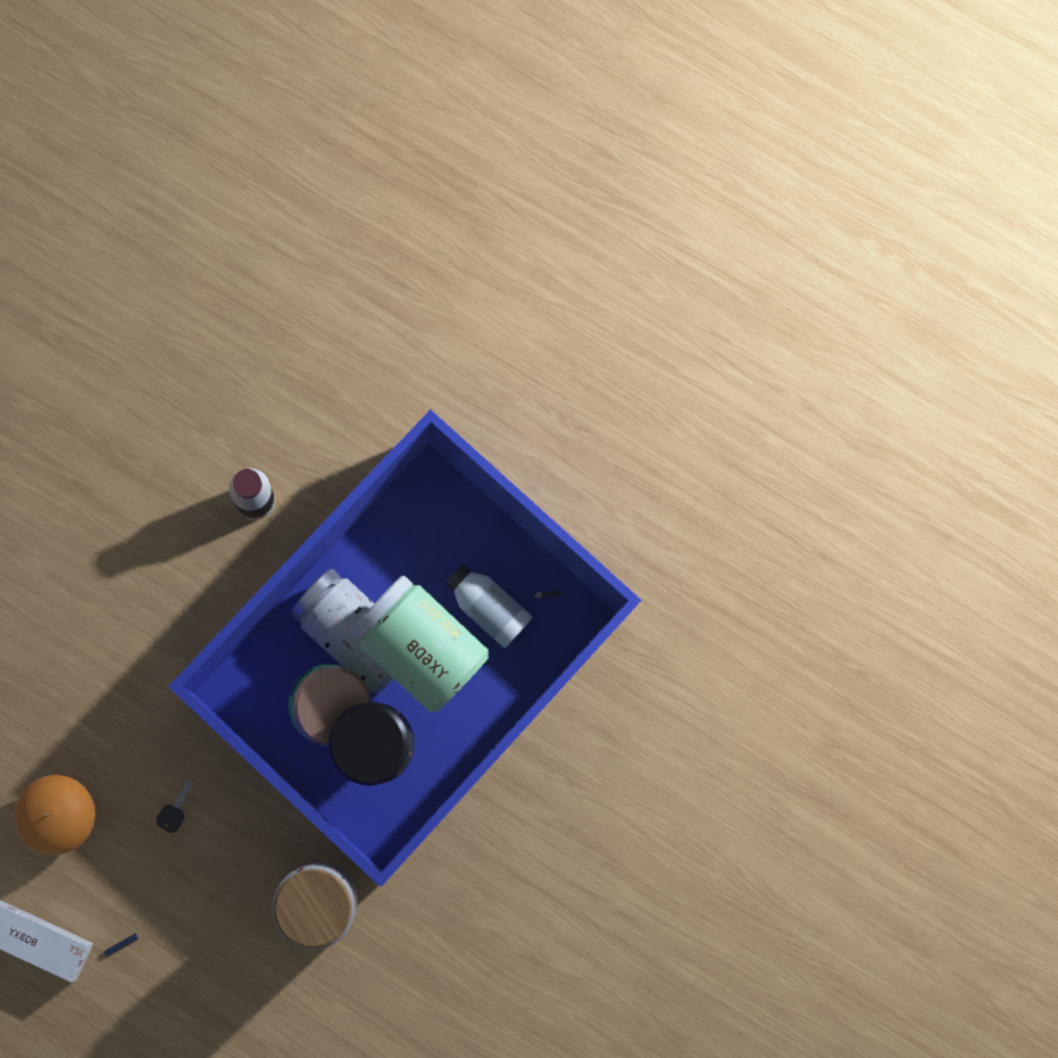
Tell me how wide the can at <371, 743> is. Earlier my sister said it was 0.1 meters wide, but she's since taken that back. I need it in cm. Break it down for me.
Depth: about 191.5 cm
Endpoints: (330, 744), (413, 744)
Size in pixels = 413 - 330 = 83 px
Focal length: about 1860 px
True size = depth * size in pixels / focal length = 191.5 * 83 / 1860 = 8.5 cm
